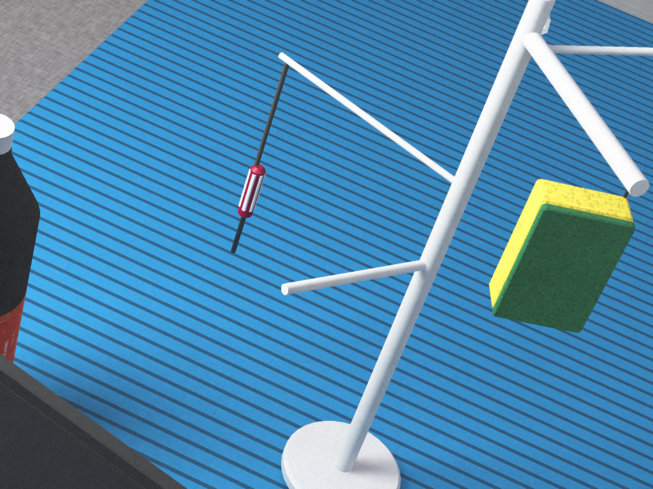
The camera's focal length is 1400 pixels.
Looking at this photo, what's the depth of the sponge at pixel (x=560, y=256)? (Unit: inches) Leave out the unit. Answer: 33.5
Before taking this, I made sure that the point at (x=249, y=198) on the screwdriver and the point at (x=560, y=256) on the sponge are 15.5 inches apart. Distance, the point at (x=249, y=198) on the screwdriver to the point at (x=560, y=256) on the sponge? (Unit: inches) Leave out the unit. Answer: 15.5
